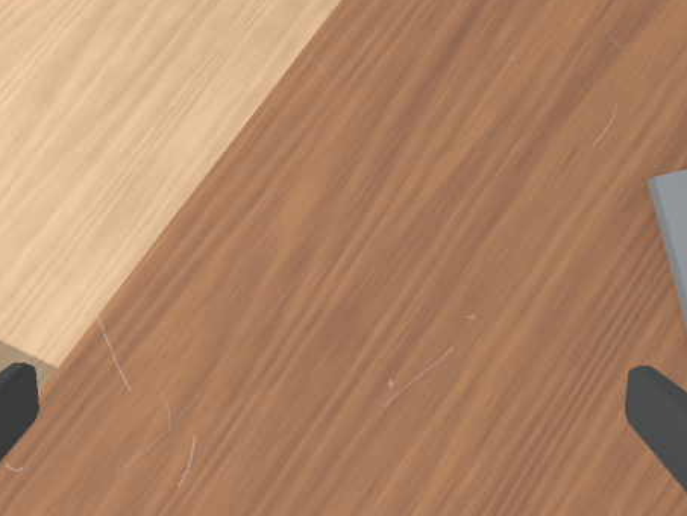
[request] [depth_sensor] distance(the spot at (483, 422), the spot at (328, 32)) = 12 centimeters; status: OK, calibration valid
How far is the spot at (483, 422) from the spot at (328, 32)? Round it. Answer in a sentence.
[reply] The vector from the spot at (483, 422) to the spot at (328, 32) has a length of 12 centimeters.
